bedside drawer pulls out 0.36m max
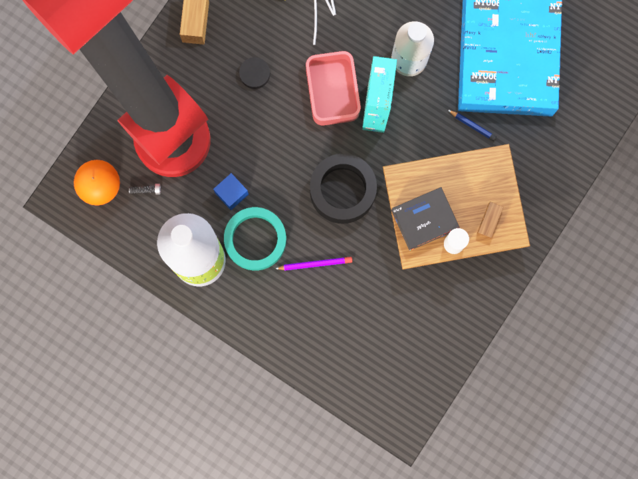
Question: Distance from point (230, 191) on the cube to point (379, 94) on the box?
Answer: 0.31m.

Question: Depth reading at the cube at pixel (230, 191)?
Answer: 2.13m.

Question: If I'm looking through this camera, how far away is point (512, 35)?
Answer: 2.15m.

